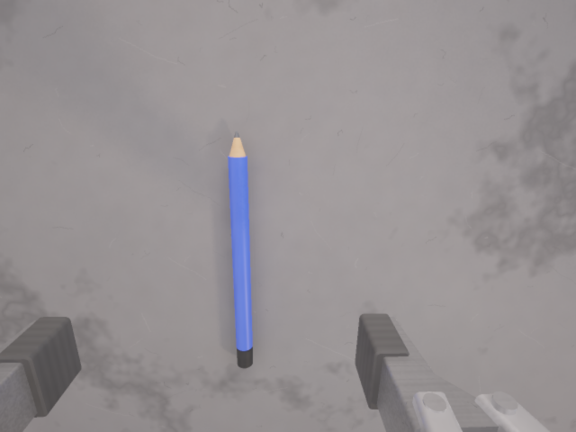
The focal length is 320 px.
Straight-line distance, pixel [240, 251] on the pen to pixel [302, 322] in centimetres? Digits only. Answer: 4.7
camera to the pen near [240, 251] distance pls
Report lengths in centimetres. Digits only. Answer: 12.9
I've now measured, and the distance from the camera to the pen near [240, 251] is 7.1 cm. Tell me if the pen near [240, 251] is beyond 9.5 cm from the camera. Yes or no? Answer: No
